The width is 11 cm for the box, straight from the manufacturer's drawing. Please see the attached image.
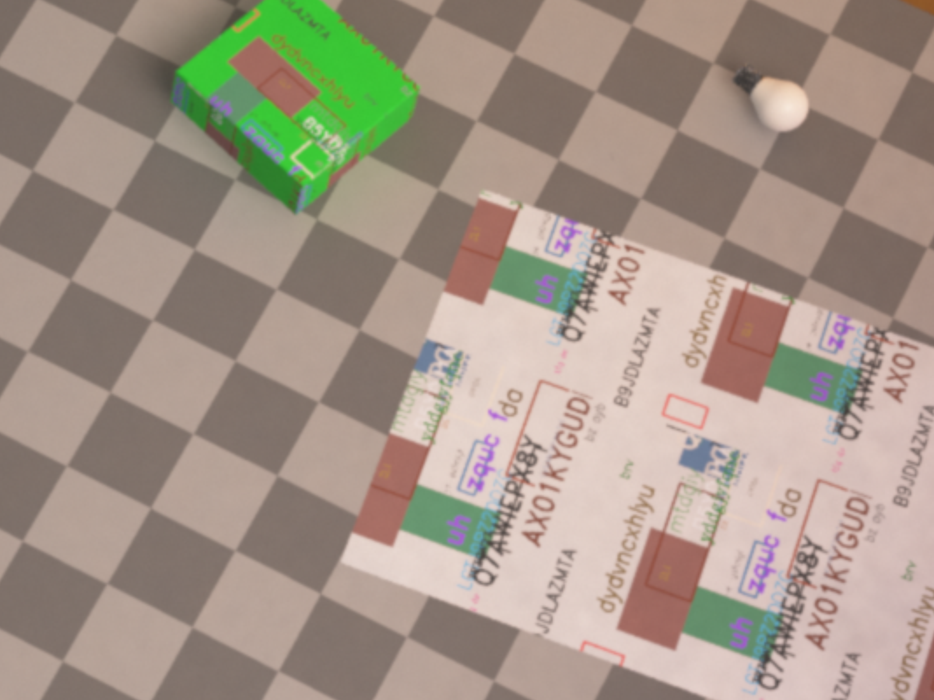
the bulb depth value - 233 cm.
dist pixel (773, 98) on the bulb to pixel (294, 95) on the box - 28 cm.
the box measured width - 11 cm.
